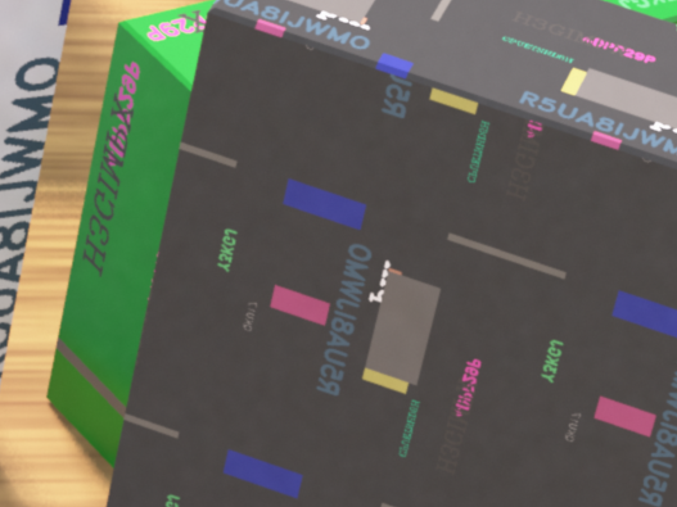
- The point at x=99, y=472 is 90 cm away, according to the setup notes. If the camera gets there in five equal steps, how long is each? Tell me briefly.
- That would be 18 cm.
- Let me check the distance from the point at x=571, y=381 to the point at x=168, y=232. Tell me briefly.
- It comes to 6.8 cm.
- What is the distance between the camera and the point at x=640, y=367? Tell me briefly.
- 72.5 cm.
